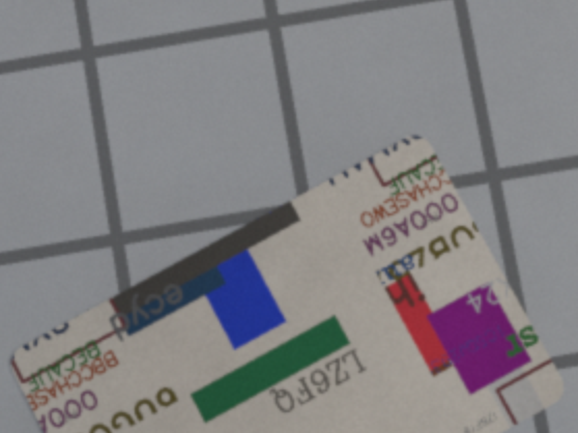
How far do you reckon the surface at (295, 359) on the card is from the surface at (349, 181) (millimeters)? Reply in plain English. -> The Euclidean distance from the surface at (295, 359) on the card to the surface at (349, 181) measures 33 millimetres.
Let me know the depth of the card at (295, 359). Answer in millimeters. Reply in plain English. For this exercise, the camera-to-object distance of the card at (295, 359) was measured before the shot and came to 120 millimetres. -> The camera is separated from the card at (295, 359) by 120 millimetres.
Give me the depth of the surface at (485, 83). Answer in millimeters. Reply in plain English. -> The range from the camera to the surface at (485, 83) is 122 millimetres.
